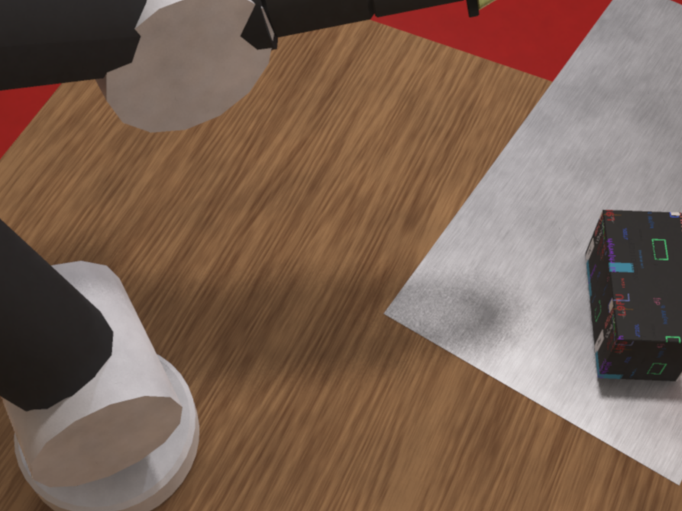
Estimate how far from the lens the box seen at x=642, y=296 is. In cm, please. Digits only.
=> 81.5
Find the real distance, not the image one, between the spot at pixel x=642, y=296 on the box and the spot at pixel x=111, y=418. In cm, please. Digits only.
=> 43
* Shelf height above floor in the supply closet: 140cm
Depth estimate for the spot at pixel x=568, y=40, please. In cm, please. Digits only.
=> 231.1
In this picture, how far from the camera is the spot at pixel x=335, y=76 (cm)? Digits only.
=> 103.3
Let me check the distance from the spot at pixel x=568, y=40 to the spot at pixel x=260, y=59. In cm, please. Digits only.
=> 181.9
